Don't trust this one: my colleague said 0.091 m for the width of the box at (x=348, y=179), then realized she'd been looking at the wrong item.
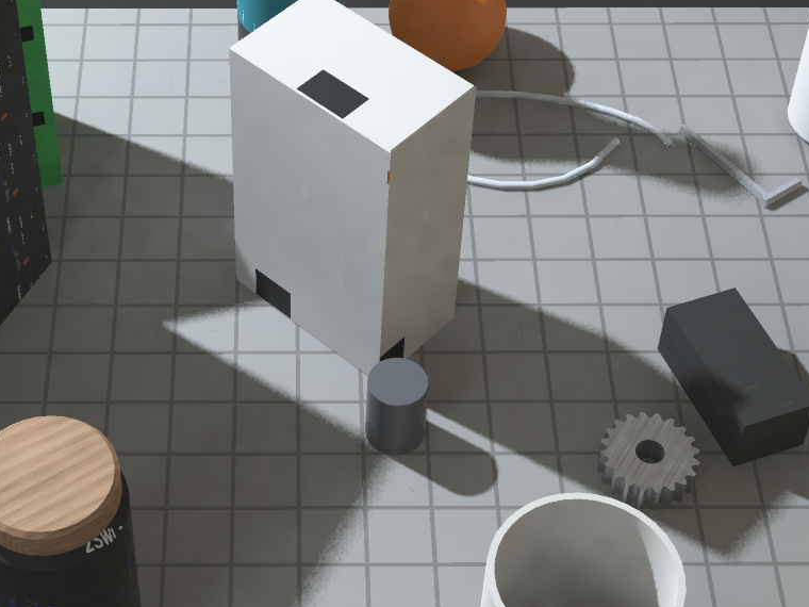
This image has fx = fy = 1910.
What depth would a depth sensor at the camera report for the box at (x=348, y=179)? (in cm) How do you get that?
Physical span ≈ 11.4 cm
Edge pixels: (233, 171), (465, 193)
Span in the image = √((465 − 233)² + (193 − 171)²) = 233 px
Depth = focal length × physical span ÷ span in the image = 1910 × 11.4 ÷ 233 = 93.5 cm
